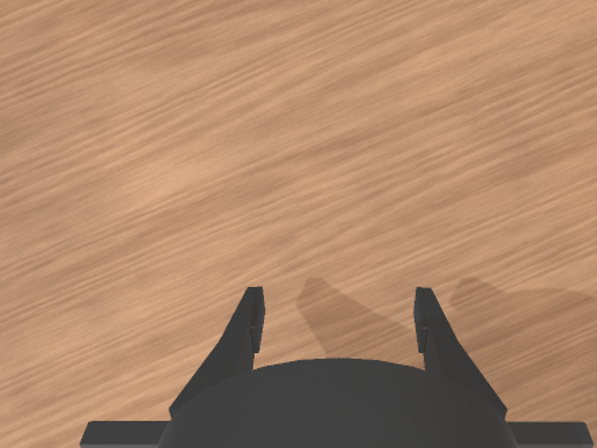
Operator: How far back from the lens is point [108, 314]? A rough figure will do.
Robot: 17 centimetres
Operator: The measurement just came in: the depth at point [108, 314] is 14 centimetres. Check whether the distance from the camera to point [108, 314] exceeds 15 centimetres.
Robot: No
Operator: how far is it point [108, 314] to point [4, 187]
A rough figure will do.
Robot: 4 centimetres
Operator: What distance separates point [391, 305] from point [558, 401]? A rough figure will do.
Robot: 5 centimetres
